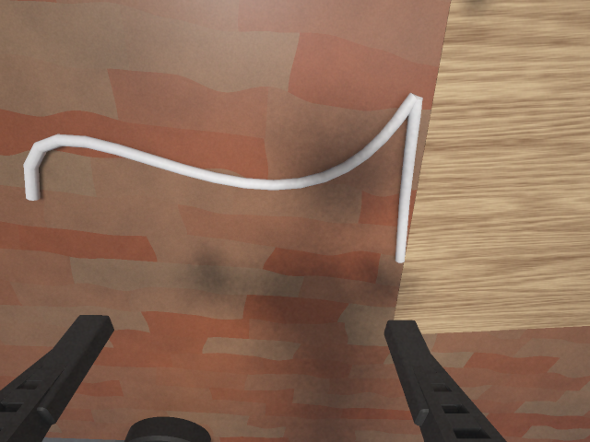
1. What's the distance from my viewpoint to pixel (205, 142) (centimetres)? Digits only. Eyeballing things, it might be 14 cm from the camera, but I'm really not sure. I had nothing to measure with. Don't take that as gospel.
16
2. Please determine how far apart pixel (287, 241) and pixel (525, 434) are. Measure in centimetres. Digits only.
39
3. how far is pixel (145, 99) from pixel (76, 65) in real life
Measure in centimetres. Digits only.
3
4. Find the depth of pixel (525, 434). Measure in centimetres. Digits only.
34
